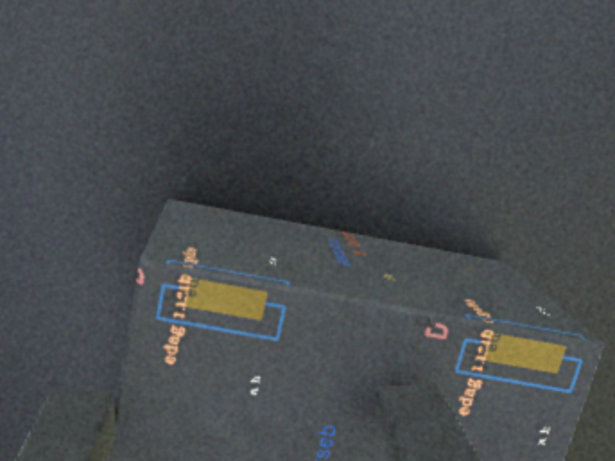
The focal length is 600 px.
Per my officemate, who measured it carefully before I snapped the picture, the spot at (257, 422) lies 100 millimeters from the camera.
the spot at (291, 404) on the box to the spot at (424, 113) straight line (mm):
65
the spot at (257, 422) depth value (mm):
100
